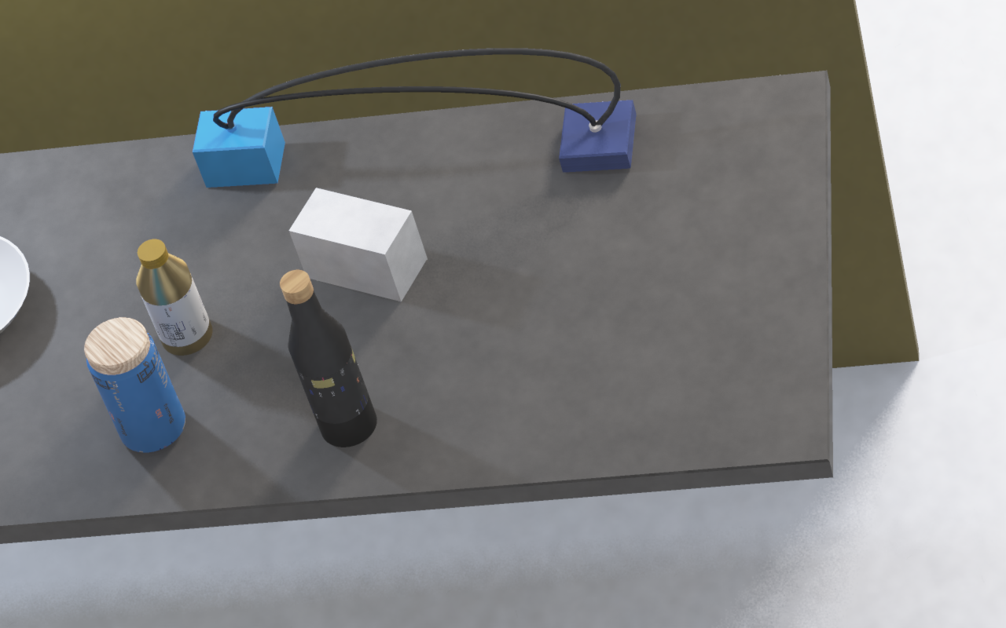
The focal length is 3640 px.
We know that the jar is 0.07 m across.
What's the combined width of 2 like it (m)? 0.14
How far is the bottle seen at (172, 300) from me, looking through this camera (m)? 3.78
